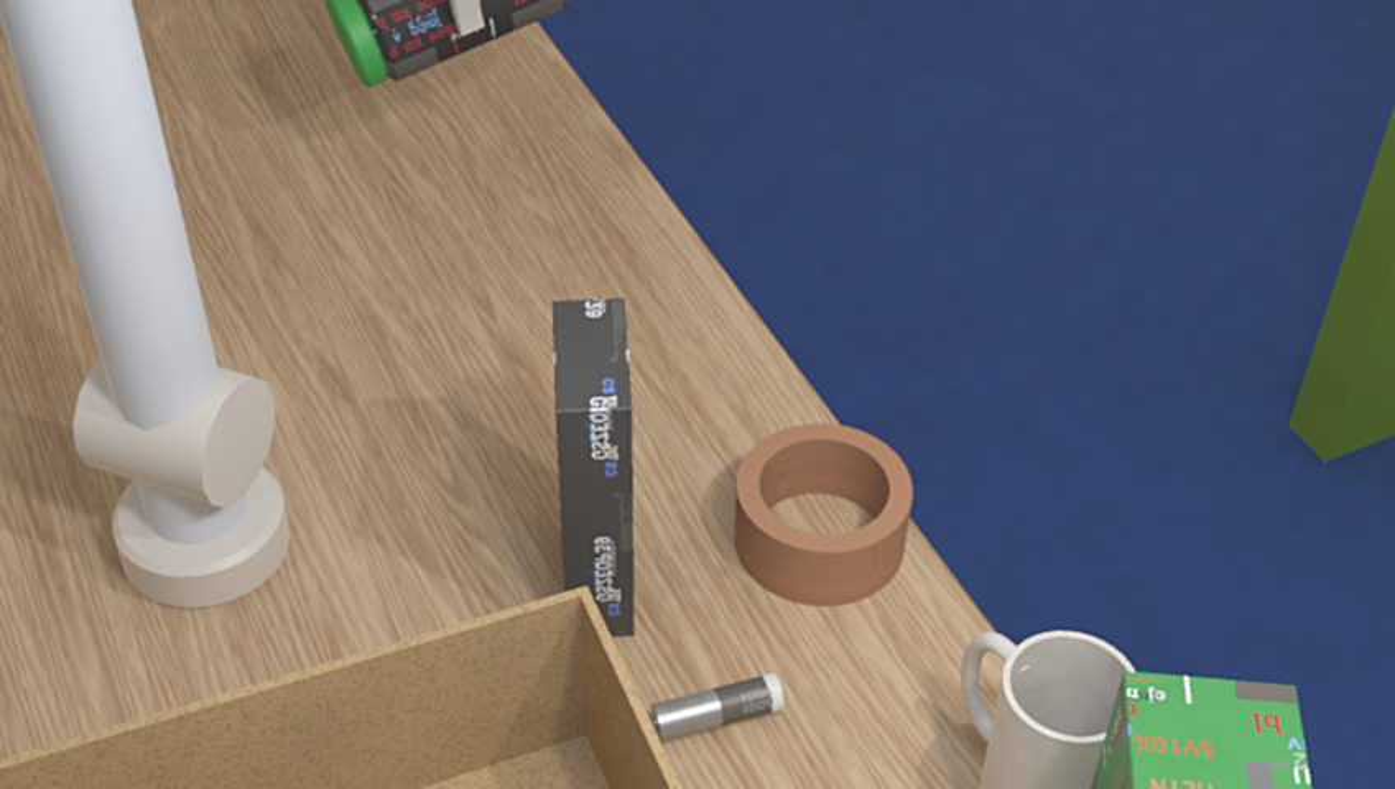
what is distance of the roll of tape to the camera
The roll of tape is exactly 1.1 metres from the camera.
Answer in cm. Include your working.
Depth ≈ 110.0 cm (as stated)
Answer: 110.0 cm
